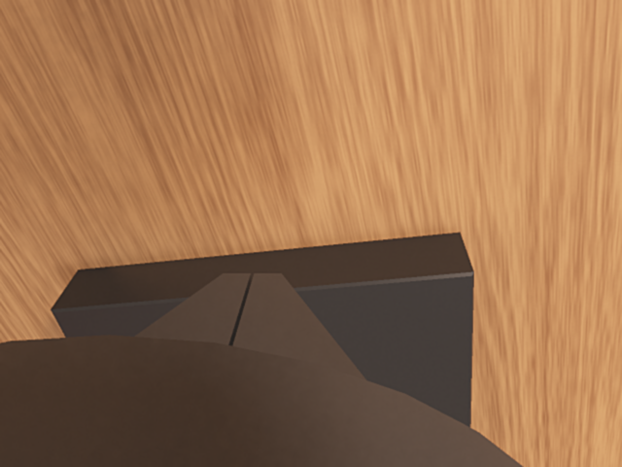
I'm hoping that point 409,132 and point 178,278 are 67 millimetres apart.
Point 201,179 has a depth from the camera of 168 millimetres.
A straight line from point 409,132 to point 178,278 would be 88 millimetres long.
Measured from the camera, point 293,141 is 159 millimetres away.
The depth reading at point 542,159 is 159 millimetres.
